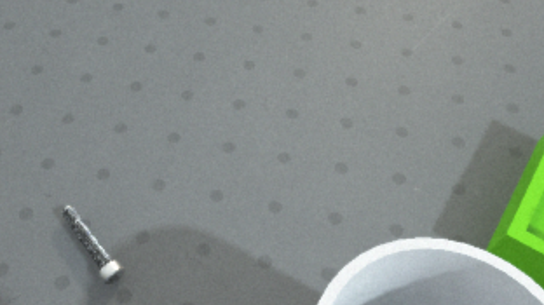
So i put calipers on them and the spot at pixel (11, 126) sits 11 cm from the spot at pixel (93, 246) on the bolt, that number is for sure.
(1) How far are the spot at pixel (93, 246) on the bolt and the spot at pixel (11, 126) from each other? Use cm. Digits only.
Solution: 11
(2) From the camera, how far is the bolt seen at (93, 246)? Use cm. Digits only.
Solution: 29.8
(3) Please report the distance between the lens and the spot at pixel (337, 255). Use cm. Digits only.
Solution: 32
